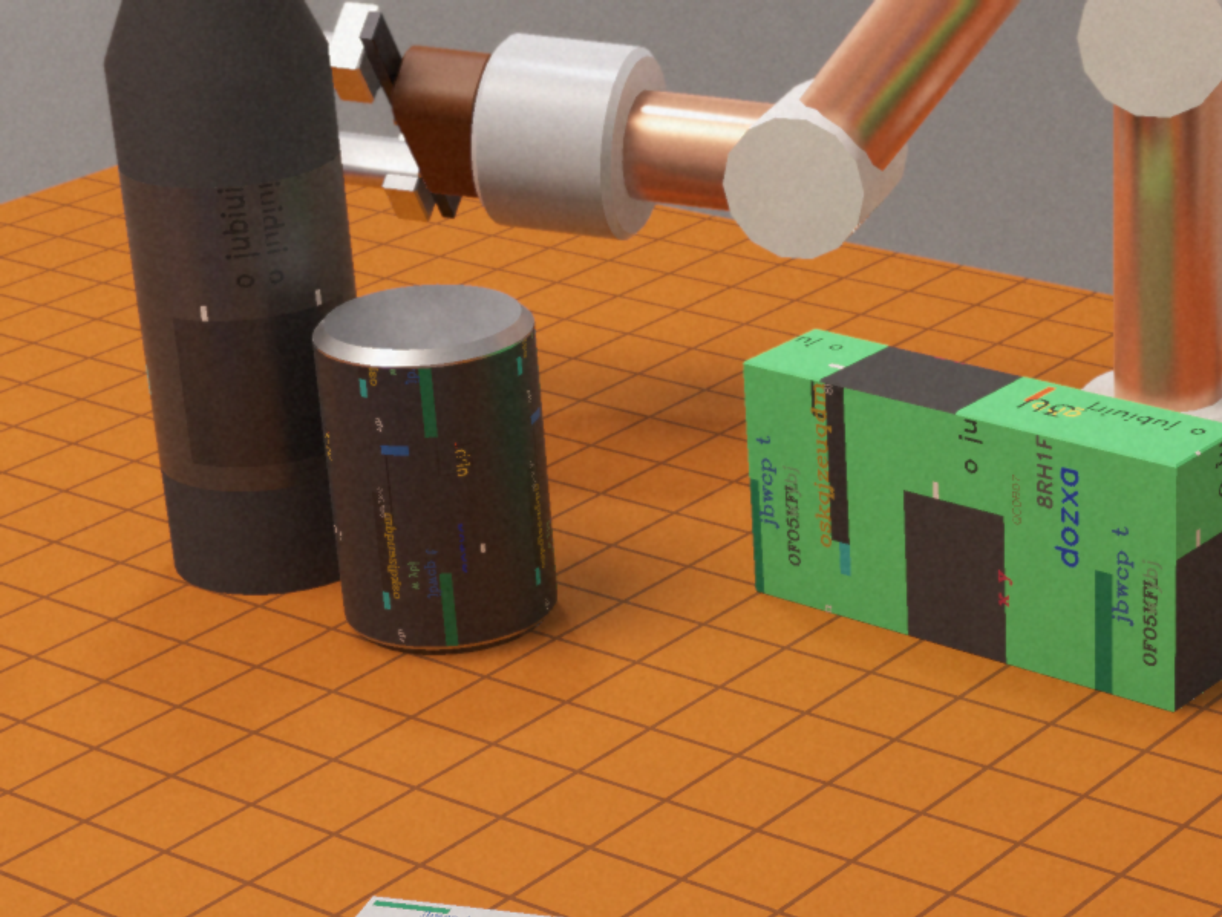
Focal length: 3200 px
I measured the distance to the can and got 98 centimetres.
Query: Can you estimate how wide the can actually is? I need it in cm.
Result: Width-wise, the can comes in at 6.7 cm.
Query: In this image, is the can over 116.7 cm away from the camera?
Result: No.
